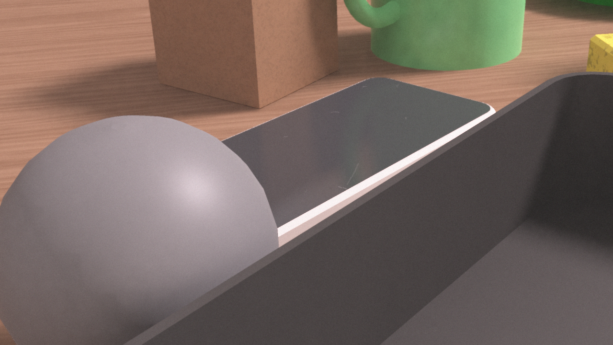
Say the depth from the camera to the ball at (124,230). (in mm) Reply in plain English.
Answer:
Looks like 156 mm.
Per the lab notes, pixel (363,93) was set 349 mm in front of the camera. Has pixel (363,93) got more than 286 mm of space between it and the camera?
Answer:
Yes
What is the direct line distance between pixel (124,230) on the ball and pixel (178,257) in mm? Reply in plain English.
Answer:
Straight line: 12 mm.
